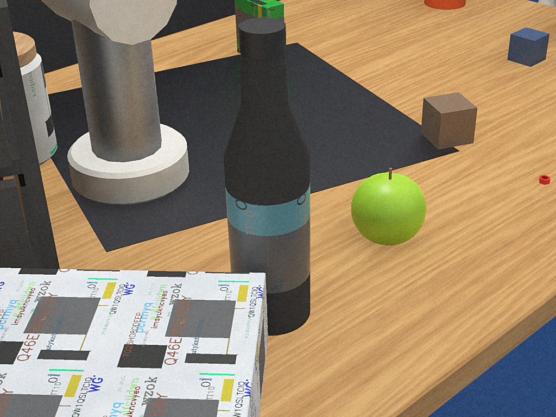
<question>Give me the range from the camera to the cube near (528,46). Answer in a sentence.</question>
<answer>Measured from the camera, the cube near (528,46) is 1.043 m away.</answer>
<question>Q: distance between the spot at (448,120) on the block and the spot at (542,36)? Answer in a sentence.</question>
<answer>The vector from the spot at (448,120) on the block to the spot at (542,36) has a length of 0.276 m.</answer>
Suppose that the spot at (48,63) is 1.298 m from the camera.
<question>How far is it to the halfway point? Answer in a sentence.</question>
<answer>That would be 0.649 m.</answer>
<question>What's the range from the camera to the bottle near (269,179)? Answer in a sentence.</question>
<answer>The distance between the lens and the bottle near (269,179) is 0.558 m.</answer>
